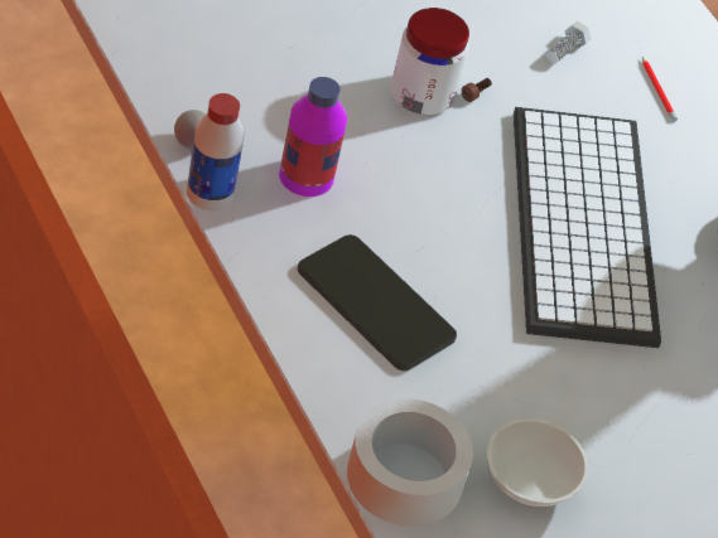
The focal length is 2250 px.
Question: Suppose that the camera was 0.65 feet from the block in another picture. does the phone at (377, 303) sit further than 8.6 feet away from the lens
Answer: No

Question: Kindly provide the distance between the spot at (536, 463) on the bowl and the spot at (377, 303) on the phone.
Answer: 0.7 feet

